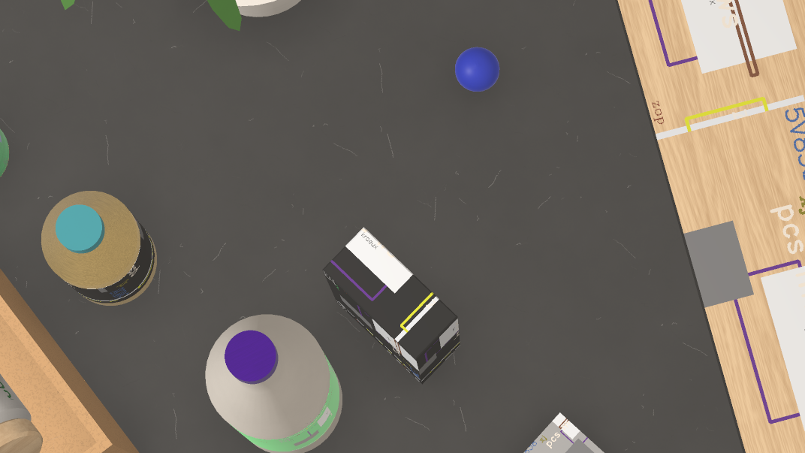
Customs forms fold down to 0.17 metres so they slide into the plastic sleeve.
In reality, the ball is 0.03 metres wide.
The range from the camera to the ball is 1.88 metres.
